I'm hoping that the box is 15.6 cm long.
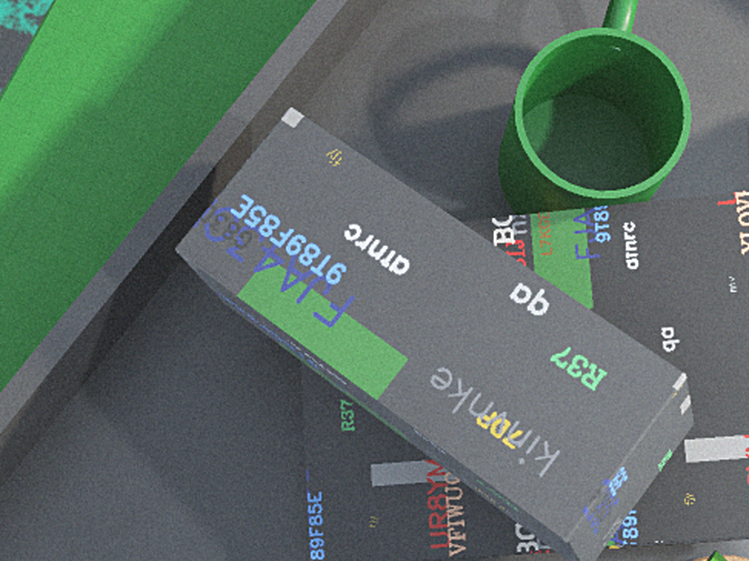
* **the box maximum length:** 19.8 cm
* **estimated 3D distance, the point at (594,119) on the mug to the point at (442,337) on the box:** 20 cm
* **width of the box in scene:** 7.7 cm
